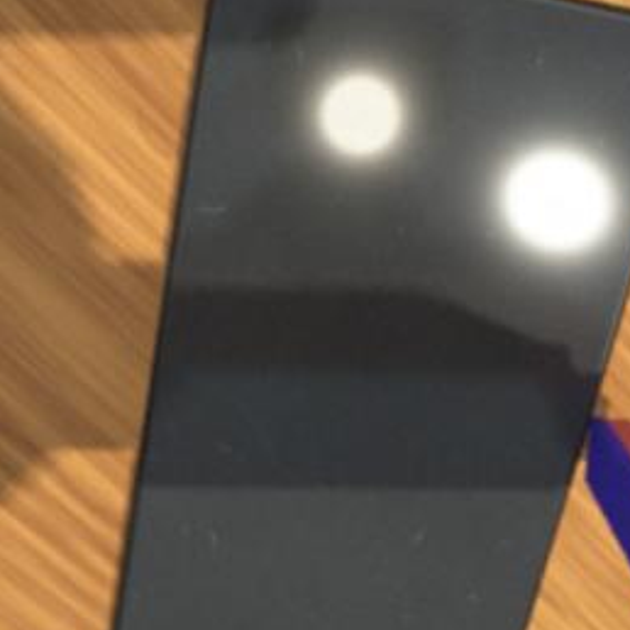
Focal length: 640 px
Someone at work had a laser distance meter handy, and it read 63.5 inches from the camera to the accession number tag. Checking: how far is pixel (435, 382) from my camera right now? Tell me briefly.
I'd say 4 inches.
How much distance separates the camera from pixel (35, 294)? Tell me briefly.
4.4 inches from the camera.
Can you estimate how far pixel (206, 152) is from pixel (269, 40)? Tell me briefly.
They're about 0.7 inches apart.
